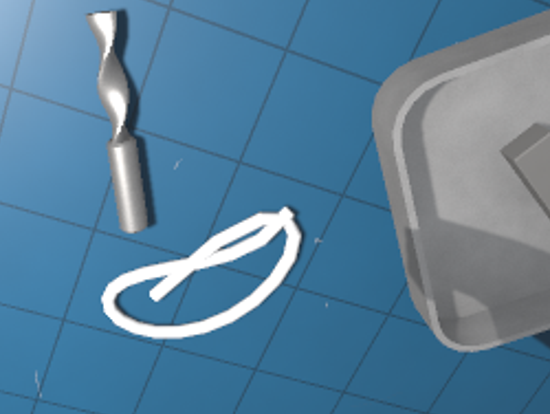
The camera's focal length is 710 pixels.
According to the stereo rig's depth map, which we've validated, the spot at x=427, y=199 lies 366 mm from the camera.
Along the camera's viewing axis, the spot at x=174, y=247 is 352 mm out.
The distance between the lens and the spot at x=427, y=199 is 366 mm.
